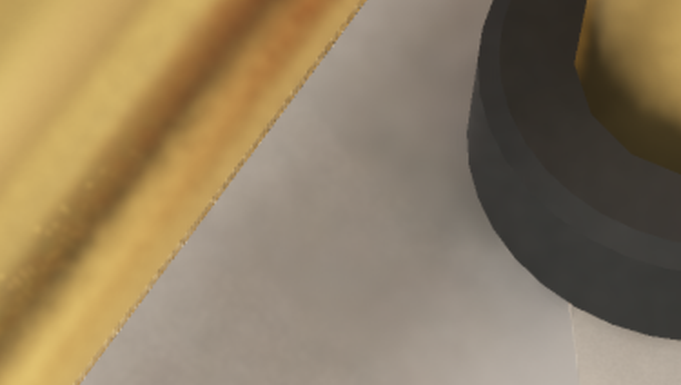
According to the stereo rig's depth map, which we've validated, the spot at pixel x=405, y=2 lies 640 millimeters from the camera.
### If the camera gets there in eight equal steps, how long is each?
80 millimeters

